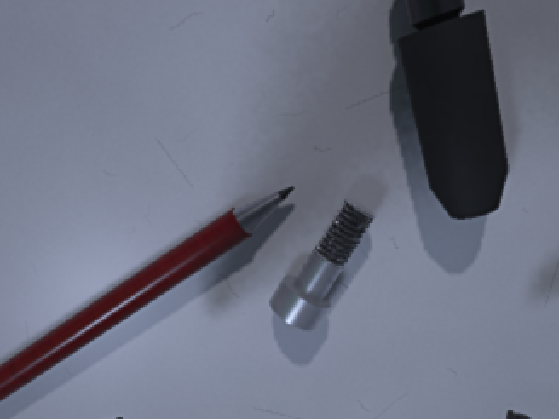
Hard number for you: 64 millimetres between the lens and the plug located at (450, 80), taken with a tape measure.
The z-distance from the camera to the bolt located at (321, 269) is 74 millimetres.
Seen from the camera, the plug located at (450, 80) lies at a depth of 64 millimetres.
